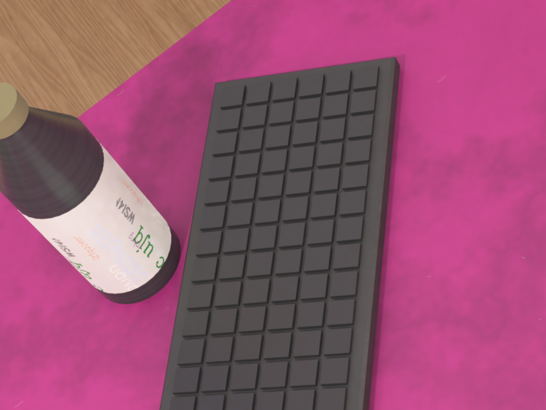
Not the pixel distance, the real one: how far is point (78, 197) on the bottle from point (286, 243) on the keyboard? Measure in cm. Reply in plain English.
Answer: Roughly 13.4cm.
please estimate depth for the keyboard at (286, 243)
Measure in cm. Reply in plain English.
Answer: 89.6cm.
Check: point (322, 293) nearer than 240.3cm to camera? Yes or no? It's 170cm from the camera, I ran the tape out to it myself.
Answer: Yes
